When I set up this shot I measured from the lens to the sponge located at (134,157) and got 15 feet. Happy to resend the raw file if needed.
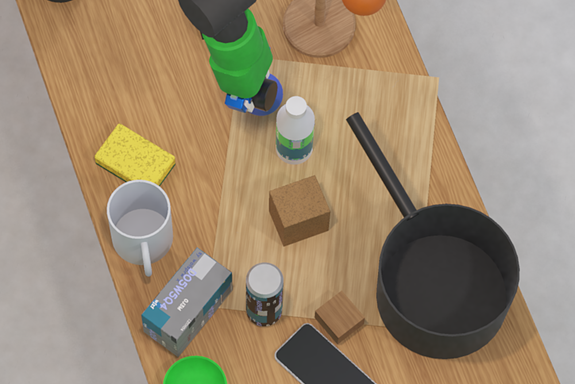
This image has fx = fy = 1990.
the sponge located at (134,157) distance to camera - 15 feet.
